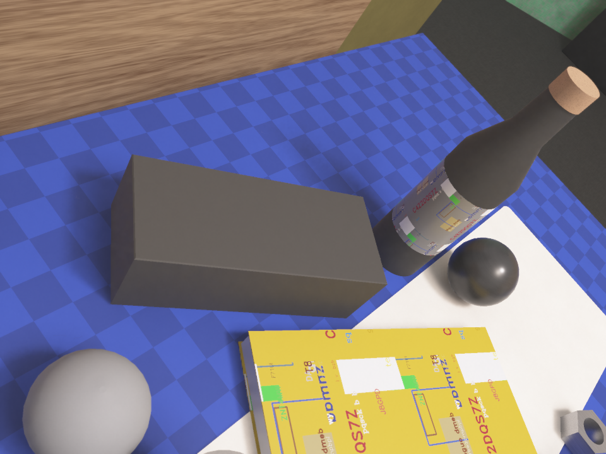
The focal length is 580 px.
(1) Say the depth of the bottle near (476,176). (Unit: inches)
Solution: 17.7
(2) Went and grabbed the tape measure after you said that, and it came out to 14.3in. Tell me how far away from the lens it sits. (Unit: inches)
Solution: 14.3
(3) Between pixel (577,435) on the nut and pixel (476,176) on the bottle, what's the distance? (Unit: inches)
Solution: 8.3
